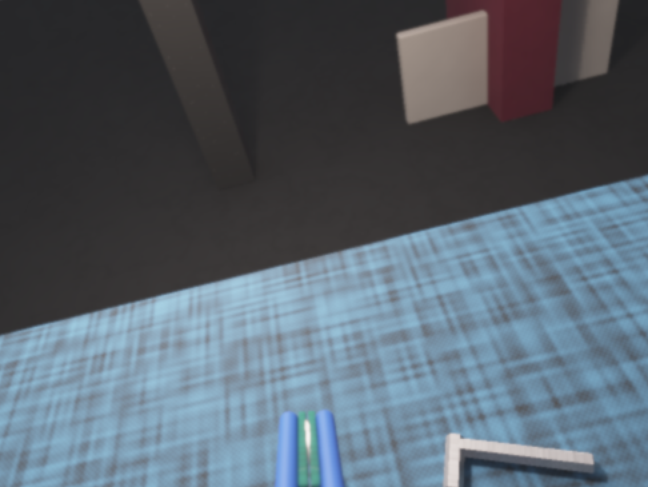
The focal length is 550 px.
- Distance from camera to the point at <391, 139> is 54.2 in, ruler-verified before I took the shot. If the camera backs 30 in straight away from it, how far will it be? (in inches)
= 84.2
